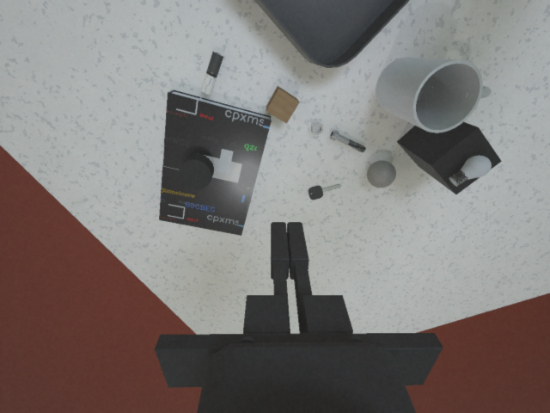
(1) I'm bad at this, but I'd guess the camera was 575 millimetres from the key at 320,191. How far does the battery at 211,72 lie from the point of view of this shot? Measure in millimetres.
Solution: 339 millimetres
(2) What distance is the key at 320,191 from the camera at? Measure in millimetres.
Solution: 447 millimetres
